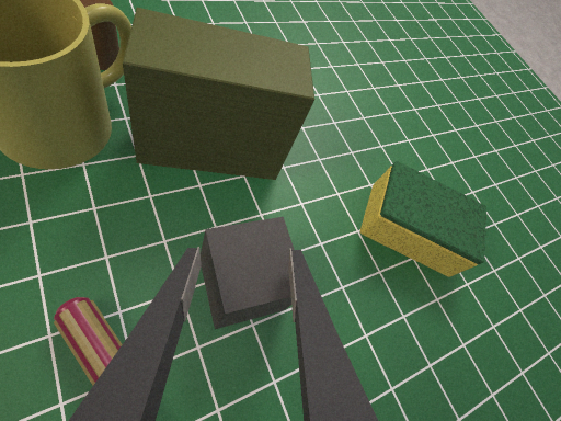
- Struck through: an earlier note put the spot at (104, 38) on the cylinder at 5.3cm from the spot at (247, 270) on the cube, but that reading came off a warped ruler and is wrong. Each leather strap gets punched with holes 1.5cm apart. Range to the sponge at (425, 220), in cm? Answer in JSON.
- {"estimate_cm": 26}
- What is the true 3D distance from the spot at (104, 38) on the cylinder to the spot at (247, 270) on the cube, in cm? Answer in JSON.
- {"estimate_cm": 21.8}
